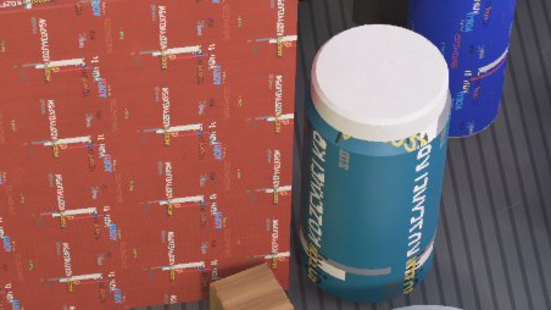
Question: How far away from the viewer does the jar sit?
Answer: 960mm

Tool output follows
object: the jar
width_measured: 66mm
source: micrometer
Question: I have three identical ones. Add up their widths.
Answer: 198mm

